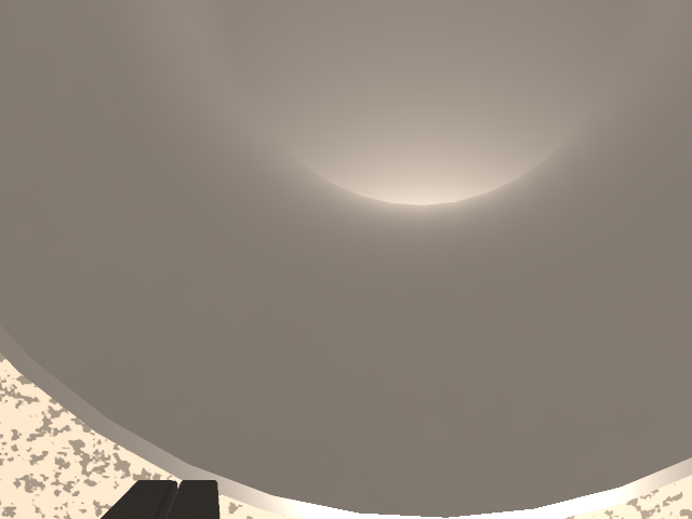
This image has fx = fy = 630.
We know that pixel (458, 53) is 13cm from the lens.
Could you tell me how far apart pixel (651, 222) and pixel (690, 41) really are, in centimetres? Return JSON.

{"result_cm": 3.7}

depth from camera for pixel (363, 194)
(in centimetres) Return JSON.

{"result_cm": 13.7}

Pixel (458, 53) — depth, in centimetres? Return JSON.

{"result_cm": 13}

